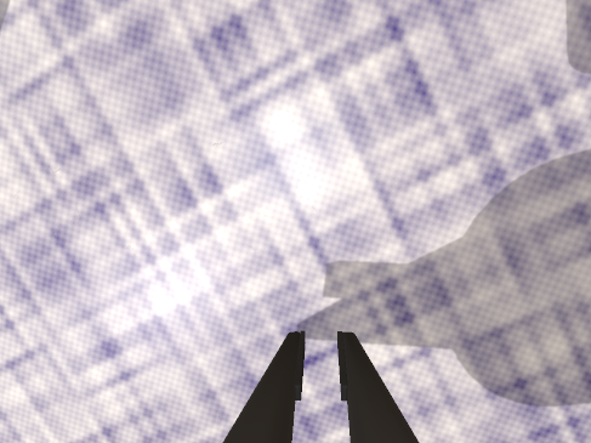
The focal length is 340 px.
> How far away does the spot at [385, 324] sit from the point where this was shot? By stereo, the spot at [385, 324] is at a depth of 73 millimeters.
73 millimeters from the camera.
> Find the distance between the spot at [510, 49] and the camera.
Depth: 63 millimeters.
